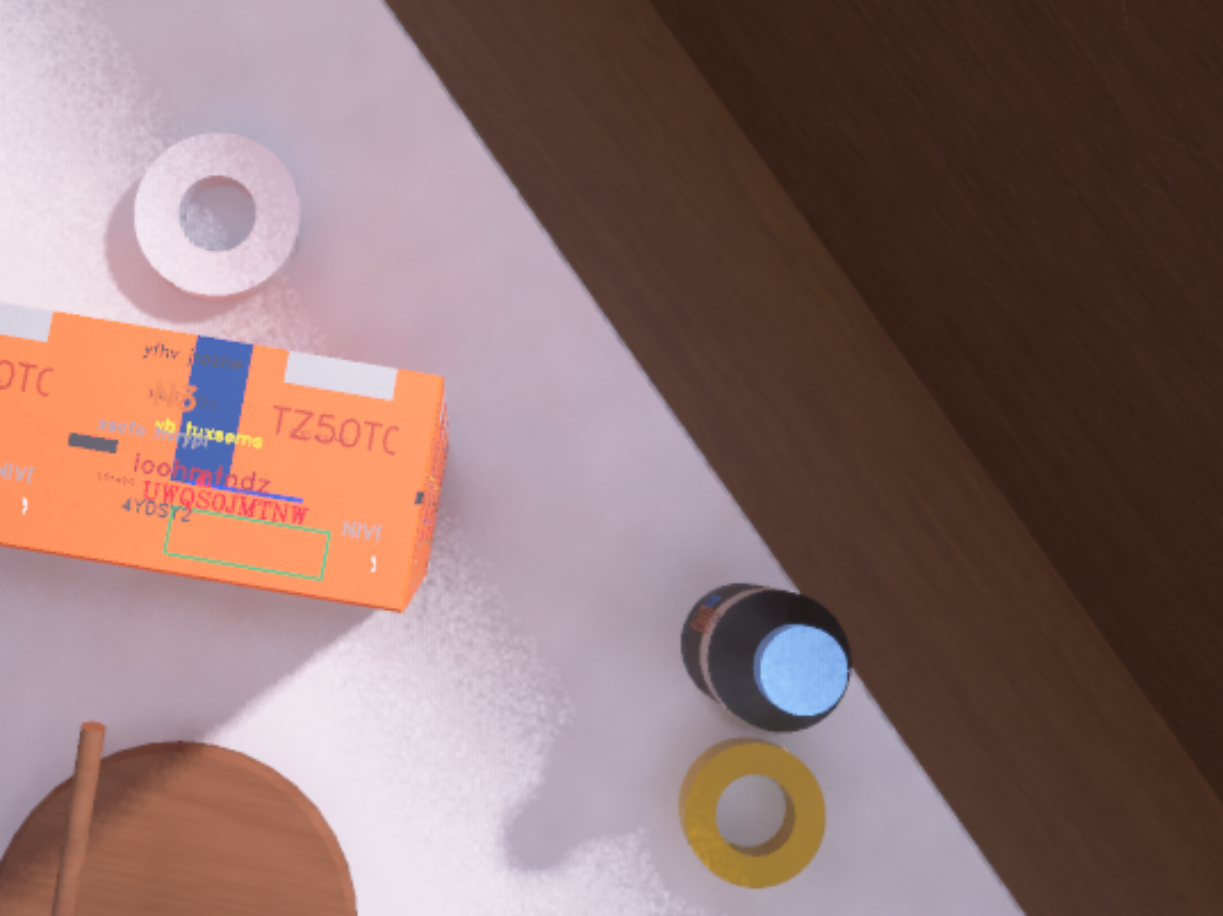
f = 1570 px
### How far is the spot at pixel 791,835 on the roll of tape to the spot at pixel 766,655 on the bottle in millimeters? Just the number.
130

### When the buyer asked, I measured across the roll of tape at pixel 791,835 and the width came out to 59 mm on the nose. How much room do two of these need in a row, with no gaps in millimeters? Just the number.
118

